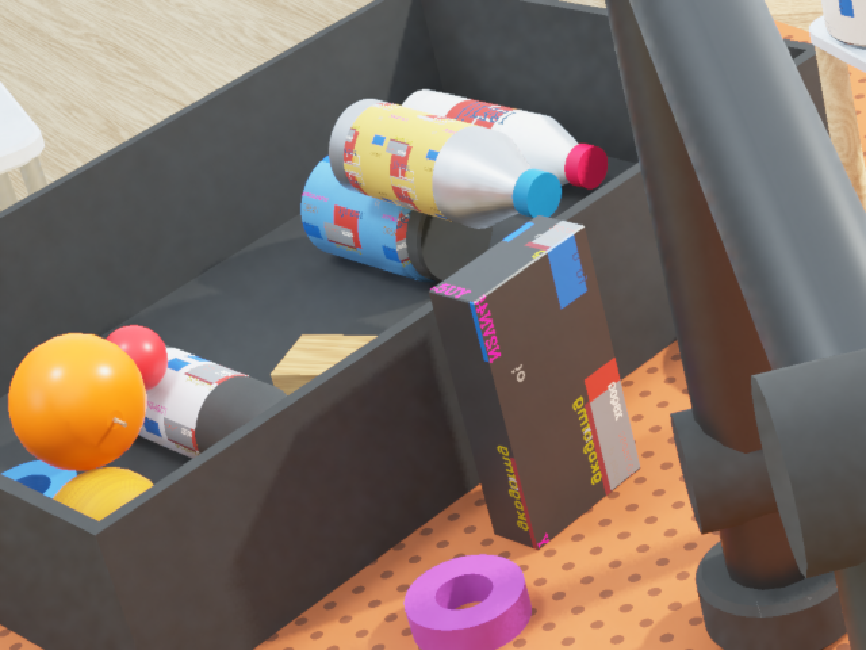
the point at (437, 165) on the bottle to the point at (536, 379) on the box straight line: 0.8 feet
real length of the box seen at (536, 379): 0.5 feet
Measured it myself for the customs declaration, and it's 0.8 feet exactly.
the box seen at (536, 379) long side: 0.8 feet
